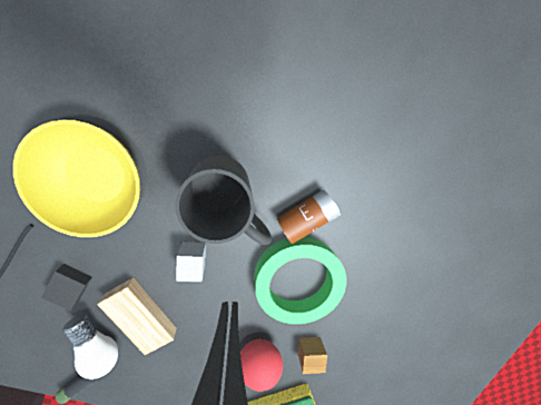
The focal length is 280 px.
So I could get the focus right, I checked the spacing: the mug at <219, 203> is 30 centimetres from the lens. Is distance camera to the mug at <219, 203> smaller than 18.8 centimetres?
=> No
